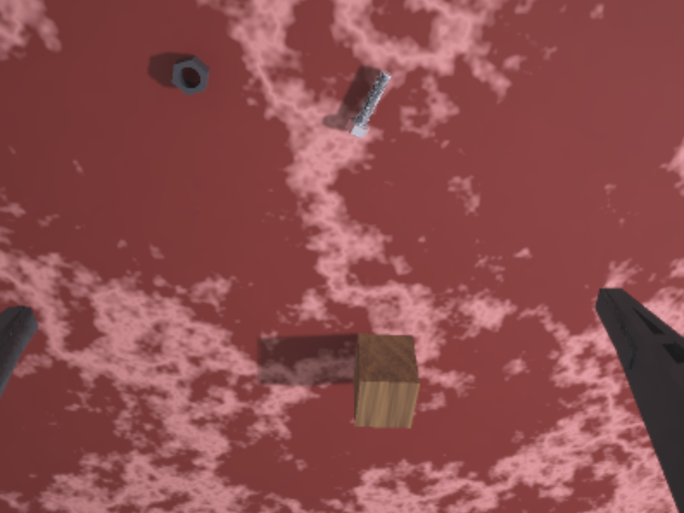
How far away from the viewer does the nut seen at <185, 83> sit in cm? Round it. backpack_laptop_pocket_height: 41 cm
about 18 cm
